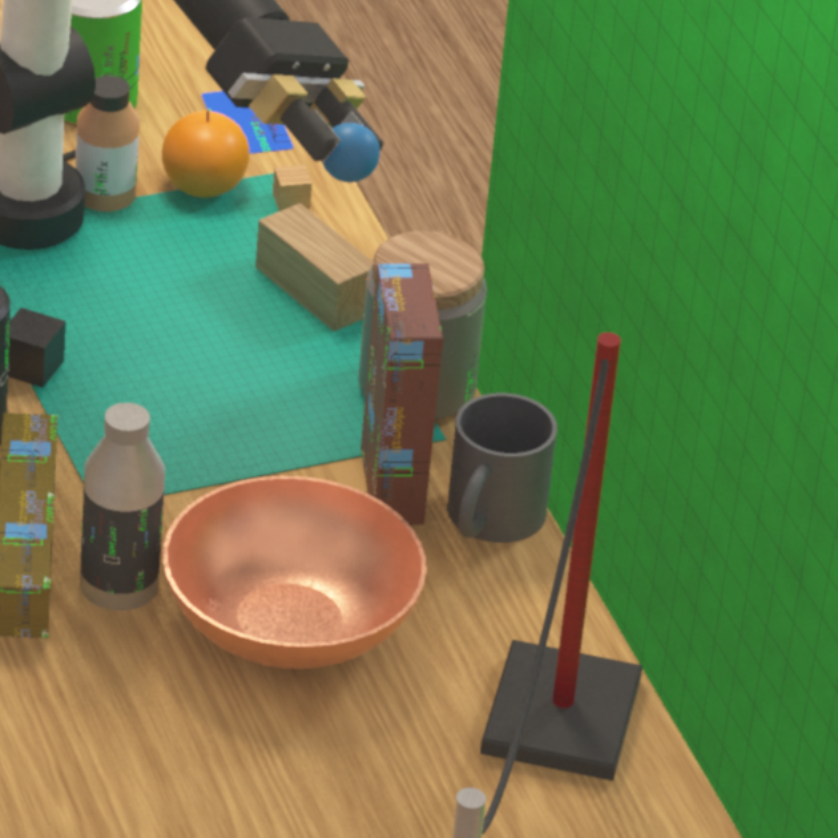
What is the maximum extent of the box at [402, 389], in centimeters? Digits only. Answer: 17
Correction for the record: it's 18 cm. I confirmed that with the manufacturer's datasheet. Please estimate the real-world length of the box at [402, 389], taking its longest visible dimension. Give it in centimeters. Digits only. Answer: 18
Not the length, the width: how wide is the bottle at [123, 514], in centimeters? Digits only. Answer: 6
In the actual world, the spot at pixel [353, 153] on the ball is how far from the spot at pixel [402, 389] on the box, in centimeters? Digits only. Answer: 20
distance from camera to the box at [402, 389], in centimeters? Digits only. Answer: 337
